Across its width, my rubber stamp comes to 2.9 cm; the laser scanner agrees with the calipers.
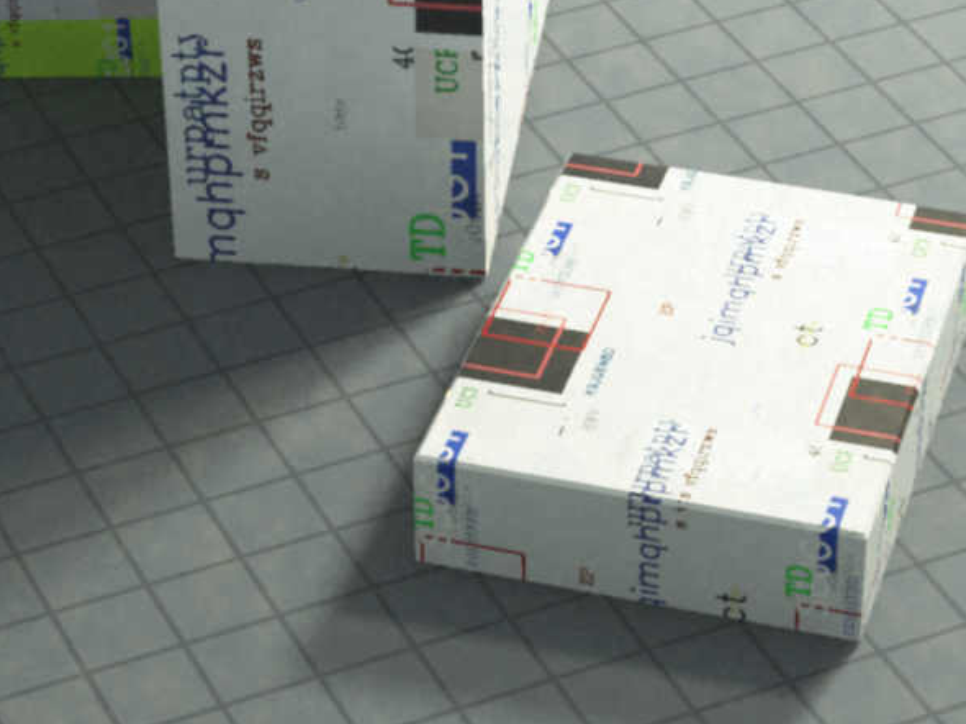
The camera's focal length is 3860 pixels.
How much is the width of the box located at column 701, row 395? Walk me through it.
Depth ≈ 64.1 cm
Edges: (472, 347), (931, 431)
Span in pixels = √((931 - 472)² + (431 - 347)²) = 467 px
Actual span = depth × span in pixels / focal length = 64.1 × 467 / 3860 = 7.8 cm
